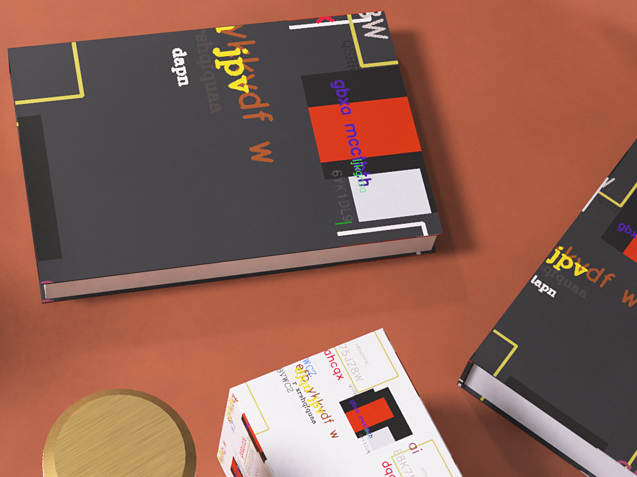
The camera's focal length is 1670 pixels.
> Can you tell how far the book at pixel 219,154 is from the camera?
Roughly 76.7 centimetres from the viewpoint.
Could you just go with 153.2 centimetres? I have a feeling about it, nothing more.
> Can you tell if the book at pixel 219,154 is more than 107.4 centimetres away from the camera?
No.
